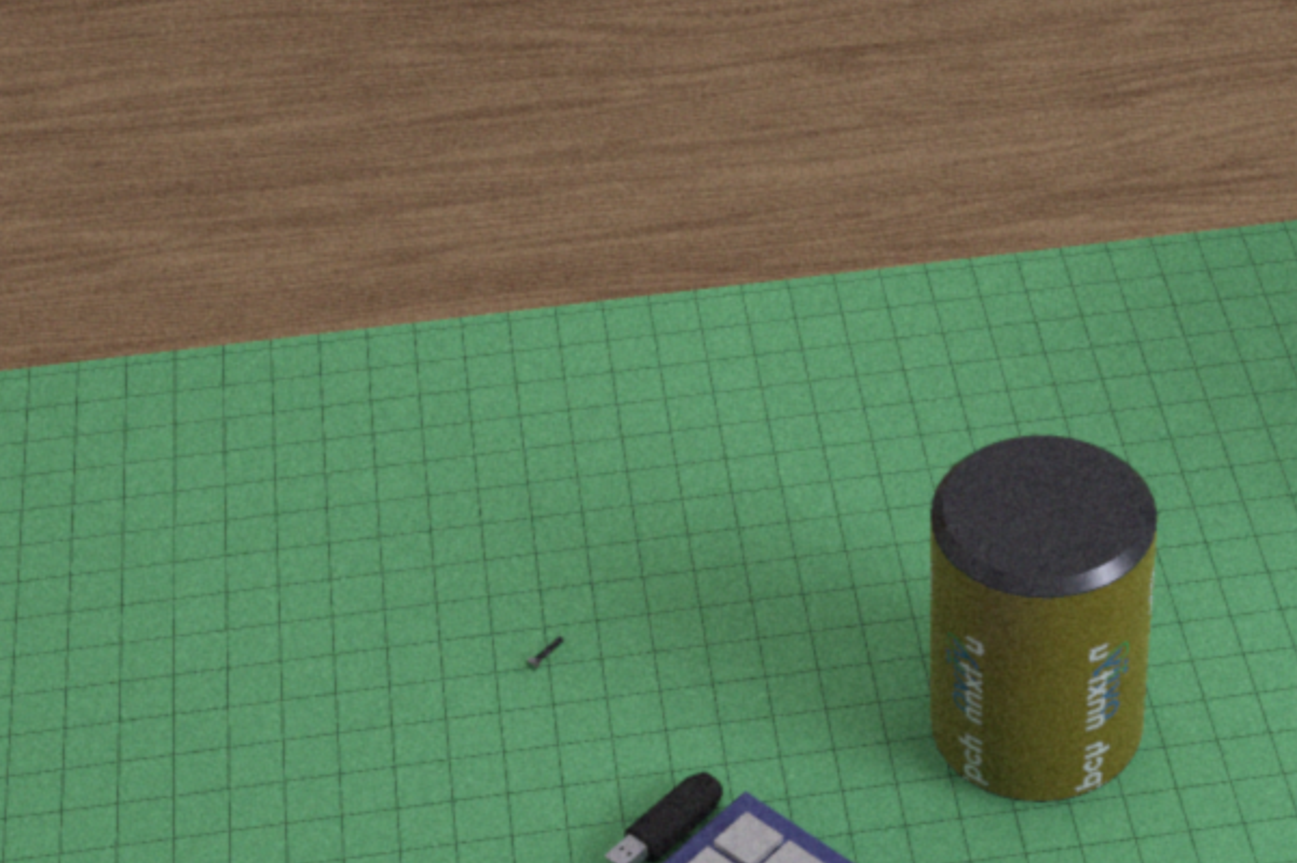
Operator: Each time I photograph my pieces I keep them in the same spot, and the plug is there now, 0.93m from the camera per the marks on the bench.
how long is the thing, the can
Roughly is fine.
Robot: approx. 0.11m
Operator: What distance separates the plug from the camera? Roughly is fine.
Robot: 0.93m
